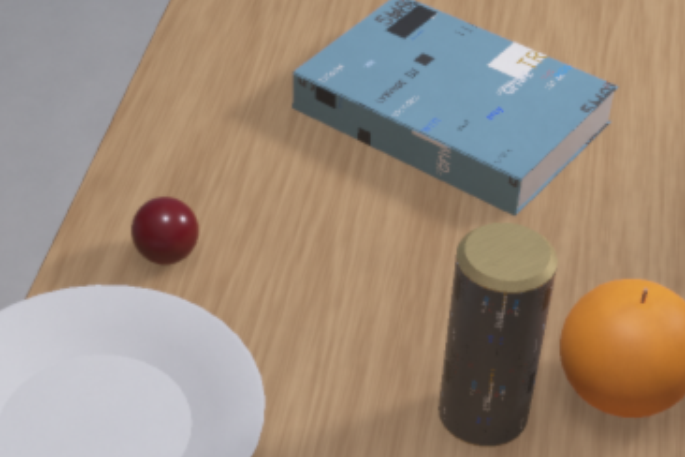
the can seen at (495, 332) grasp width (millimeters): 51
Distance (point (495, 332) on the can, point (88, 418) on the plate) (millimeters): 247
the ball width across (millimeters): 42
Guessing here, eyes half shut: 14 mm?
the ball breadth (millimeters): 42
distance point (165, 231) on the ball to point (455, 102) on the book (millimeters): 242
